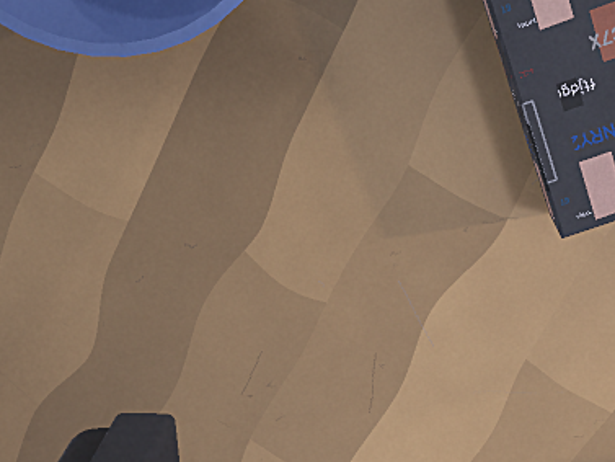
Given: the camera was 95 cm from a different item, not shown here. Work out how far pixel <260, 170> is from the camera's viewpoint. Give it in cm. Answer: 25.5
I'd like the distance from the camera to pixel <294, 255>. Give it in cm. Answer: 26.2
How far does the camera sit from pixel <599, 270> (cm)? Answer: 25.4
